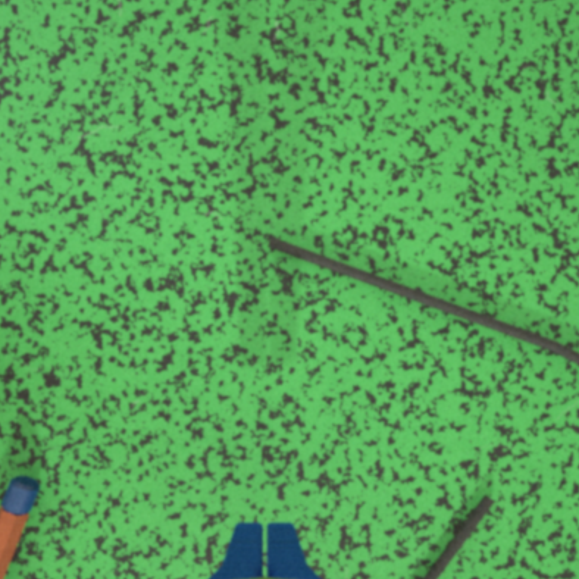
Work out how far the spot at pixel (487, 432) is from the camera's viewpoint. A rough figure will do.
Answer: ~19 cm.
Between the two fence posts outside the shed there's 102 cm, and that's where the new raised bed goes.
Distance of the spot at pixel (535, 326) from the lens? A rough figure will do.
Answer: ~19 cm.
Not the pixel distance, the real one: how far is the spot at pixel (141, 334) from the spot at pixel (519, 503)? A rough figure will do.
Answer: ~14 cm.
